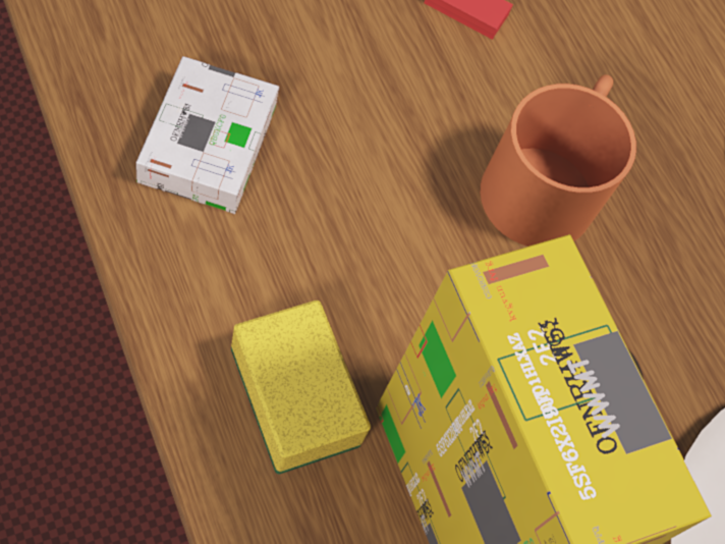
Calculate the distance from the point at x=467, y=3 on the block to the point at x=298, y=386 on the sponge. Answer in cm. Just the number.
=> 33.1
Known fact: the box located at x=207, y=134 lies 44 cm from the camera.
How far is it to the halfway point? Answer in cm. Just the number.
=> 22
